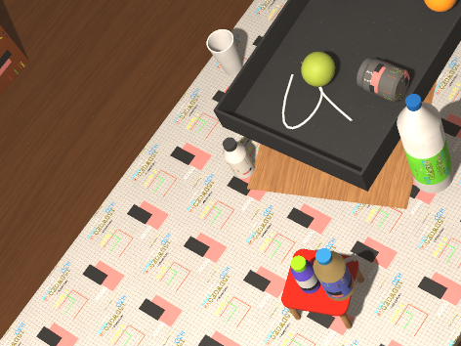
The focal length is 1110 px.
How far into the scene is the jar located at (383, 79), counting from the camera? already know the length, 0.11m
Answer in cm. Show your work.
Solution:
Physical size ~ 11.0 cm (from the question)
Edges: (359, 69), (406, 88)
Size in the image = sqrt((406 - 359)**2 + (88 - 69)**2) = 51 px
Distance from the camera = focal length * physical size / size in the image = 1110 * 11.0 / 51 = 239.4 cm
